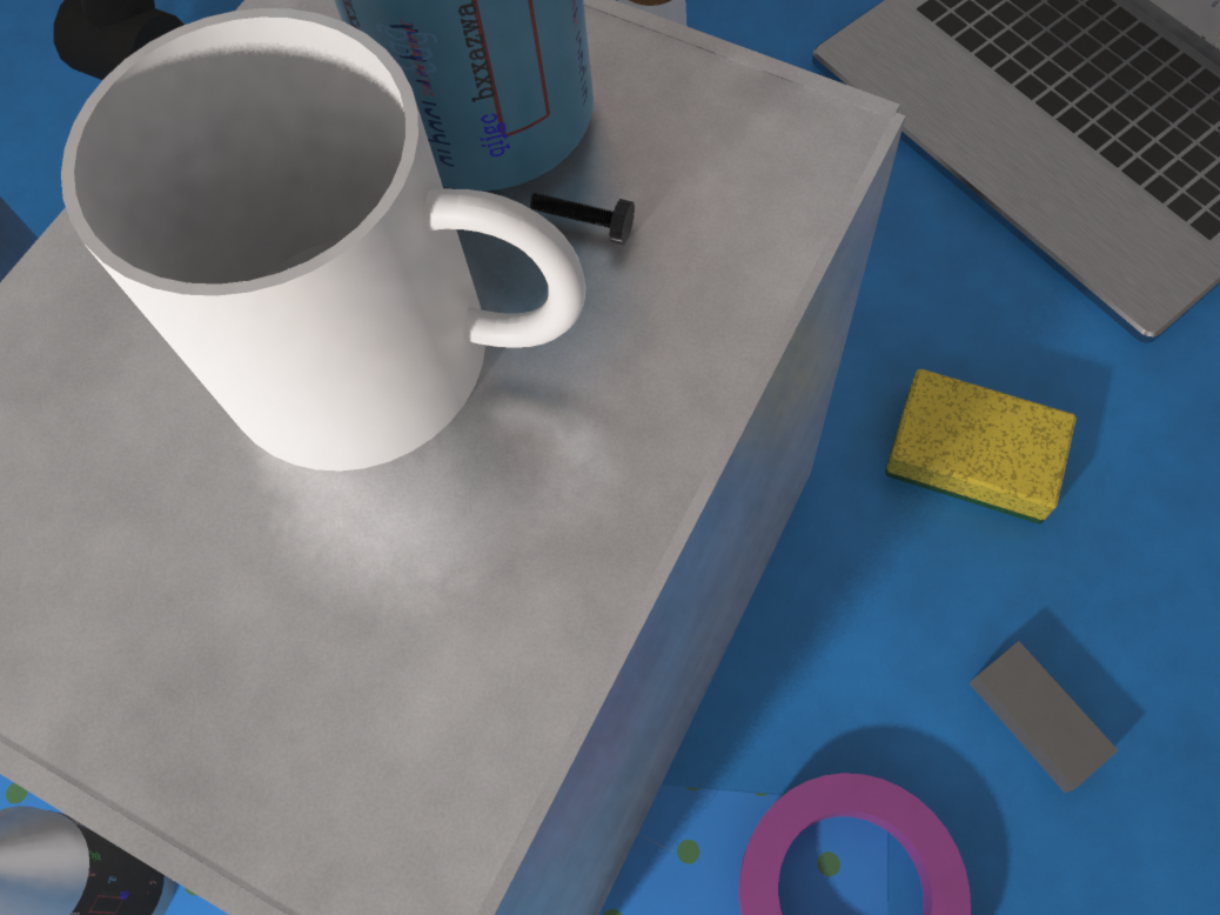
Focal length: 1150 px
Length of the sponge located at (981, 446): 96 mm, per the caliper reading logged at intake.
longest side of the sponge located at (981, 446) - 96 mm
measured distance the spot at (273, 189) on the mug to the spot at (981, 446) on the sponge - 452 mm
